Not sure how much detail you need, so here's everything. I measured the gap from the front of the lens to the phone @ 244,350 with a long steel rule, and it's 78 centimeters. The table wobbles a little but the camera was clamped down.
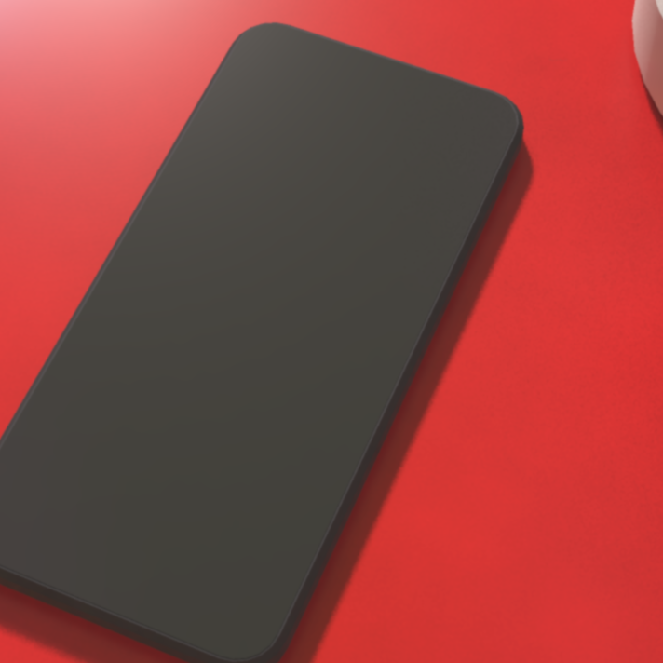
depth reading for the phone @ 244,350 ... 78 centimeters
